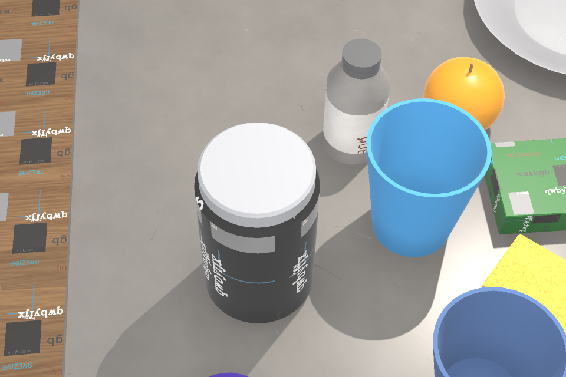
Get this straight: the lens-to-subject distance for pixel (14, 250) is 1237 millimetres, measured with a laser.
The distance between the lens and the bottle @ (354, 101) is 620 millimetres.
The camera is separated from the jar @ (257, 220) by 501 millimetres.
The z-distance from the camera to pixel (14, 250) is 1237 millimetres.
